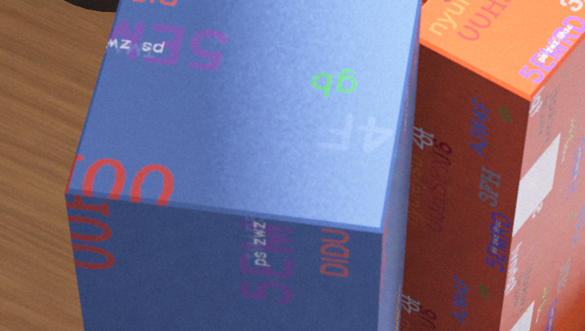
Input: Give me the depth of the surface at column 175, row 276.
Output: About 0.452 m from the camera.
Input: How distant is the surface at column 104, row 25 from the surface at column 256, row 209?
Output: My estimate is 0.295 m.
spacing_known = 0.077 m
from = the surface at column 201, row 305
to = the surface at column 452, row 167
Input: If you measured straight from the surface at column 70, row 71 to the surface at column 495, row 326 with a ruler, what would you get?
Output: Straight line: 0.201 m.
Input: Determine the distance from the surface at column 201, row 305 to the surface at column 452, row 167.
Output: 0.077 m, as you mentioned.
